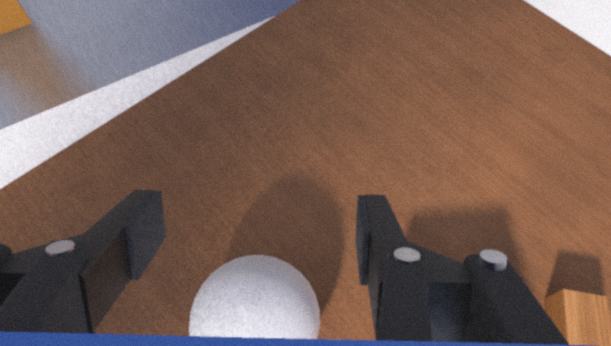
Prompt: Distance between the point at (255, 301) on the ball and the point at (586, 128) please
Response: 11 in

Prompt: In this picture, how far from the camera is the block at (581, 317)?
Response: 10 in

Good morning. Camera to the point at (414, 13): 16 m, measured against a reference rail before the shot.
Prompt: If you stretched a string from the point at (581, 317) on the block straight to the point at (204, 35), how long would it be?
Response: 61 in

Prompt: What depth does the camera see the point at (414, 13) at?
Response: Roughly 16 in. The 16 m figure must have the wrong number or unit.

